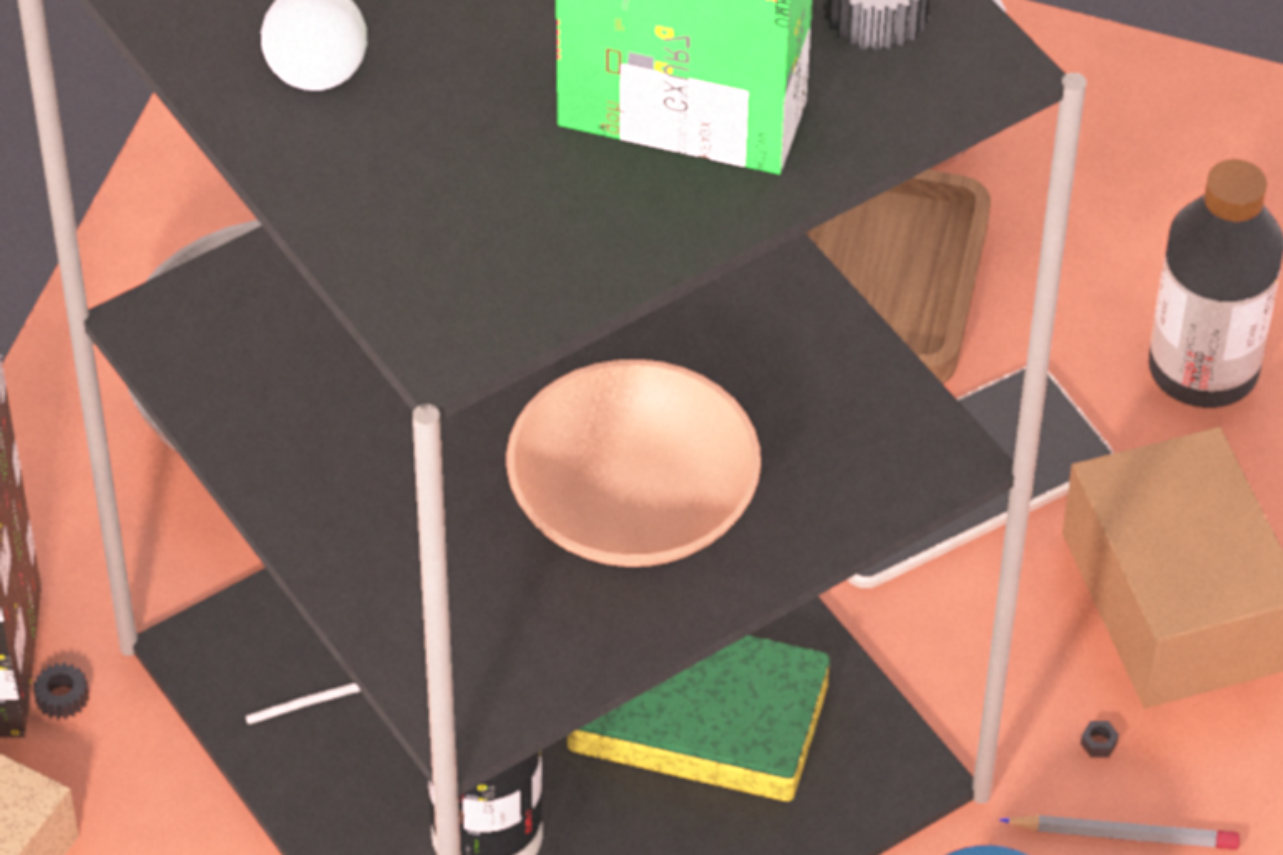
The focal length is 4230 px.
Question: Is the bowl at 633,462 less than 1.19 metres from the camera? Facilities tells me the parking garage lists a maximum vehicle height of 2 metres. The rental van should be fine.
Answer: no

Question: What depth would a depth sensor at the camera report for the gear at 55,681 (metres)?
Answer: 2.06

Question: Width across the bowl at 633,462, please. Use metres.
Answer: 0.11

